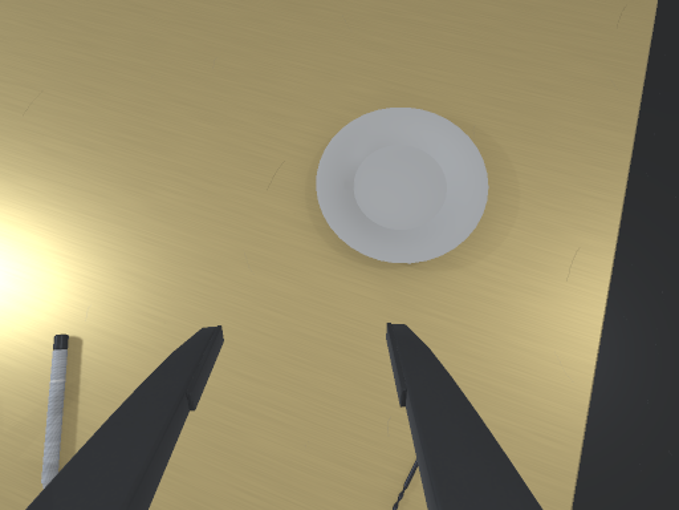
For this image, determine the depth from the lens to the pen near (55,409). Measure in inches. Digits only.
12
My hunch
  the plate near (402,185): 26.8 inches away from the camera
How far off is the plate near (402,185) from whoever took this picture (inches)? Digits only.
13.7
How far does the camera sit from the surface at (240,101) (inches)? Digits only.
15.2
